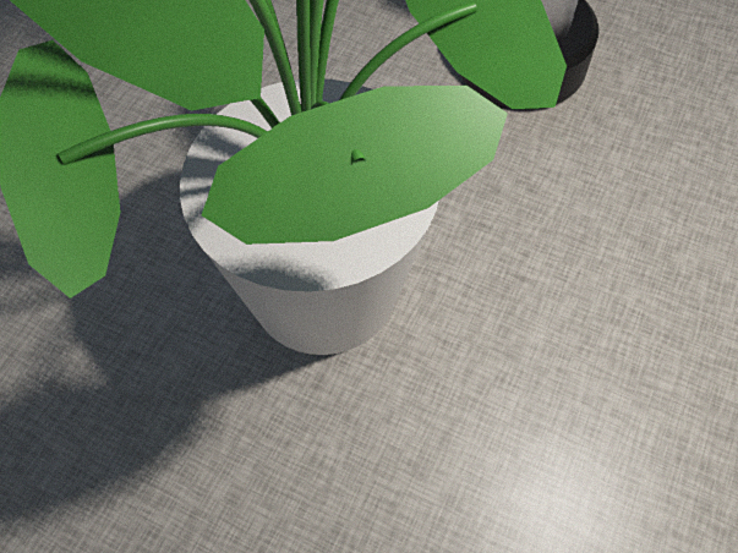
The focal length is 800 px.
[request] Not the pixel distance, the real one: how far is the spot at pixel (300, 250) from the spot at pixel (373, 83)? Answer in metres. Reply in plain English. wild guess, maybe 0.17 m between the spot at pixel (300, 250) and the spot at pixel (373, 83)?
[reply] Around 0.195 m, point to point.
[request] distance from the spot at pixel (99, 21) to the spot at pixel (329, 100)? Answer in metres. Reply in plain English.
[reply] roughly 0.184 m
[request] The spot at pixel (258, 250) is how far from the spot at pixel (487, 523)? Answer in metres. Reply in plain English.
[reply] Looks like 0.153 m.
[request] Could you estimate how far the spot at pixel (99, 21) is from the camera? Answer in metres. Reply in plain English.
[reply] Somewhere near 0.156 m.
